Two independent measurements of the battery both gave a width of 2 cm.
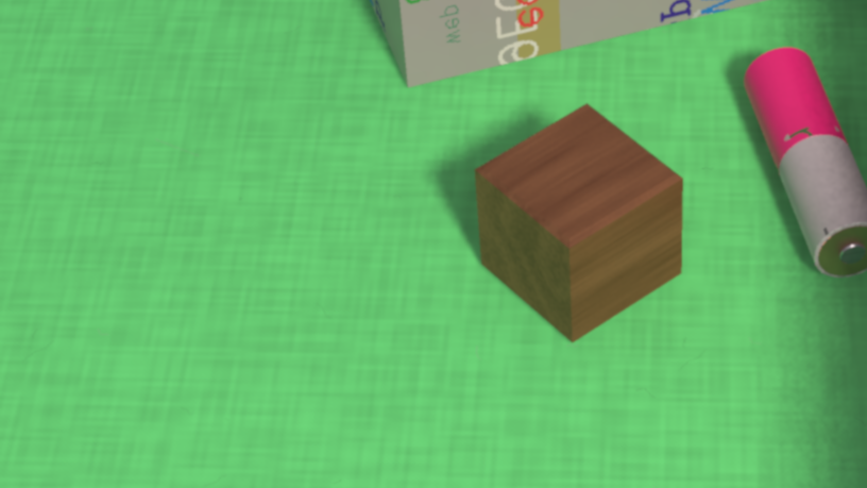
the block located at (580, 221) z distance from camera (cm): 64
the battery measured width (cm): 2
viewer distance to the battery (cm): 68
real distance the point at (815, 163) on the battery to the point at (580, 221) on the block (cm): 8
